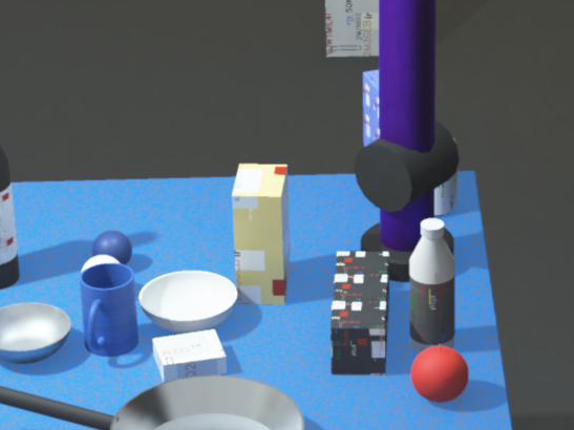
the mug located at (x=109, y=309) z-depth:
10.5 feet
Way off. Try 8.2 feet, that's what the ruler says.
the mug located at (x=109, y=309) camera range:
8.2 feet
